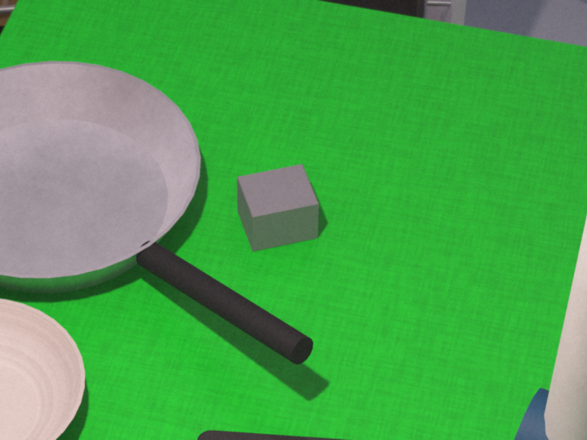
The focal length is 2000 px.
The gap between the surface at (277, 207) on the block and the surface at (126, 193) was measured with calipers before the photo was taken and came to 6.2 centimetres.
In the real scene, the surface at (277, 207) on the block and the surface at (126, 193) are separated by 6.2 centimetres, point to point.
